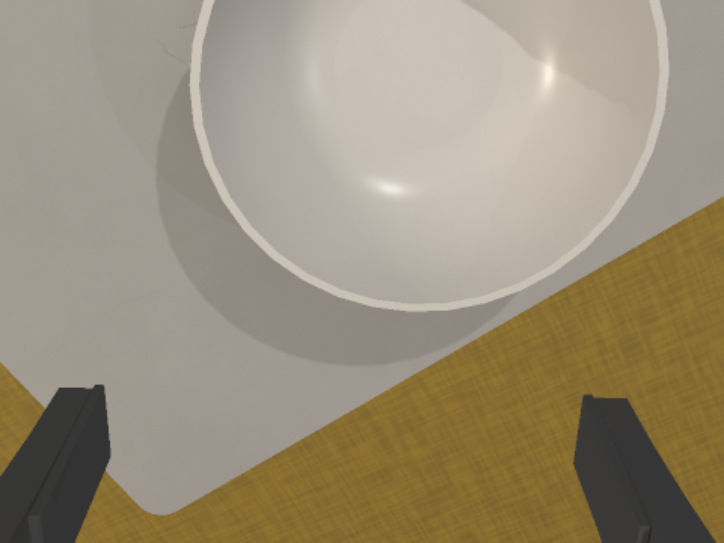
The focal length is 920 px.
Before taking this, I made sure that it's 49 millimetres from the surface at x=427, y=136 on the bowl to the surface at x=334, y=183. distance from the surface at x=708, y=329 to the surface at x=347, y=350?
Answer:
Roughly 189 millimetres.
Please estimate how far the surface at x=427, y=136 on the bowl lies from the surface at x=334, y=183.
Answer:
49 millimetres.
